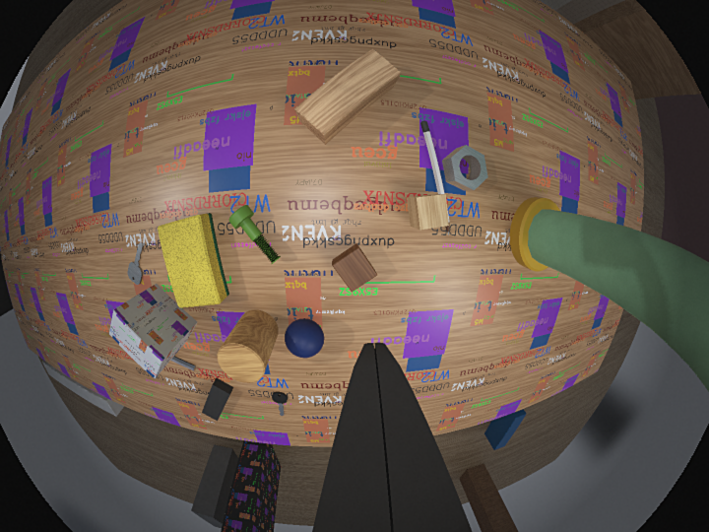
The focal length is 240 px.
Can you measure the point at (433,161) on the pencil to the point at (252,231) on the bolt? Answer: My estimate is 17.9 cm.
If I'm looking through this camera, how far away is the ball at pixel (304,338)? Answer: Close to 21 cm.
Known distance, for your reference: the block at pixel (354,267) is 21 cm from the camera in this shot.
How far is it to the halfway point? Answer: That comes to 10.5 cm.
